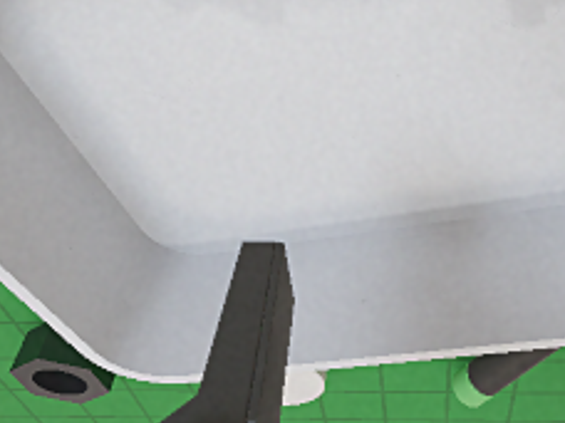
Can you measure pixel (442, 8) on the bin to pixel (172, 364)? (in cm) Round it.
15 cm
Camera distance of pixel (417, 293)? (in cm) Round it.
22 cm
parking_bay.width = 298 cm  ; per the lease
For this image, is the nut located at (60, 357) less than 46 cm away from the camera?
yes
